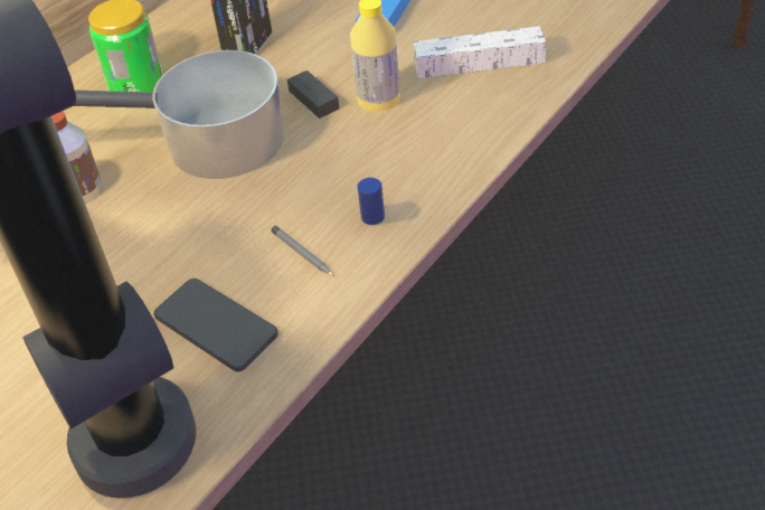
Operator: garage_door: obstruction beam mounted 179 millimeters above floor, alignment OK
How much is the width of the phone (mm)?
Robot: 66 millimeters
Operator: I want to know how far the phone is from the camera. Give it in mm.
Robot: 1106 millimeters
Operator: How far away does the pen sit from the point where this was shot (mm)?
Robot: 1183 millimeters
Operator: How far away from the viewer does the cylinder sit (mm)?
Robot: 1189 millimeters
